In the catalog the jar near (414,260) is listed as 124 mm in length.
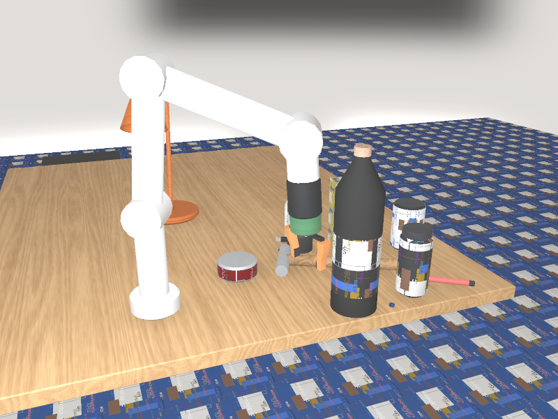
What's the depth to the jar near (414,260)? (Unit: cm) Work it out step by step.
Physical size ≈ 12.4 cm (given)
Endpoints: (410, 297), (418, 223)
Size in the image = √((418 − 410)² + (297 − 223)²) = 74 px
Focal length ≈ 520 px
Distance from the camera = focal length × physical size / size in the image = 520 × 12.4 / 74 = 87.1 cm
